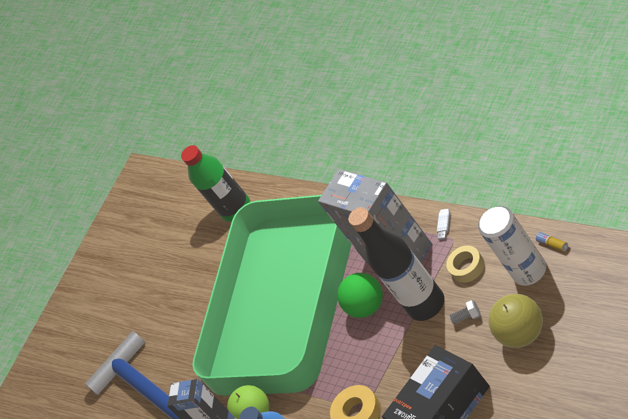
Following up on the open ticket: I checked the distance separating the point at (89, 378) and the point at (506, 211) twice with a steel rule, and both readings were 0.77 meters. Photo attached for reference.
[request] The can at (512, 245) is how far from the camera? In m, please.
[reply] about 3.06 meters
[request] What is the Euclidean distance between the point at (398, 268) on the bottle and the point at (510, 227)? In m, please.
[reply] about 0.17 meters
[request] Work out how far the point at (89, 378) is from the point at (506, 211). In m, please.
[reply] 0.77 meters
